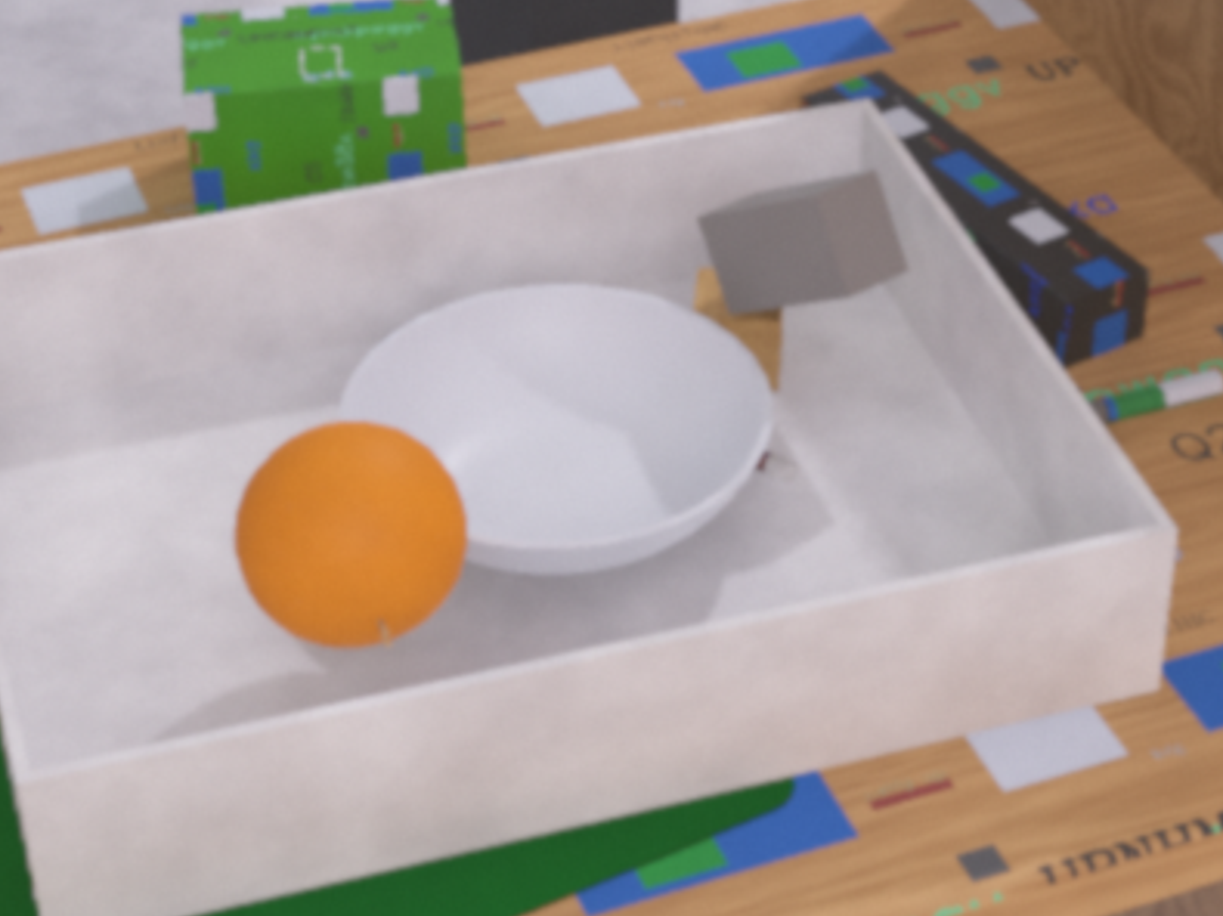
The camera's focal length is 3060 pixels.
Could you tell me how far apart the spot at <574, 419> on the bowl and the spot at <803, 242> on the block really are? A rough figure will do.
Close to 12 cm.
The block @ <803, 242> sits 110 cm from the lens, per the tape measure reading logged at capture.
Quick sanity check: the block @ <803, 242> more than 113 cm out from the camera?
no
